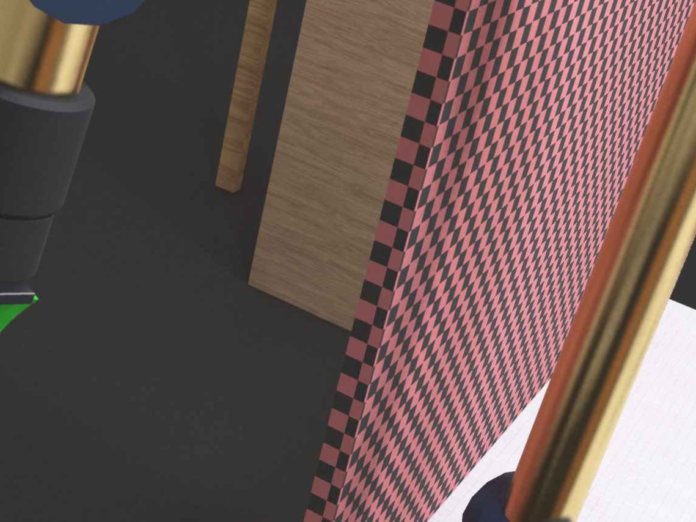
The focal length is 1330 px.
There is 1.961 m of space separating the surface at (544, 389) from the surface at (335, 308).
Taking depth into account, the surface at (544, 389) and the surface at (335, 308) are 1.961 m apart.
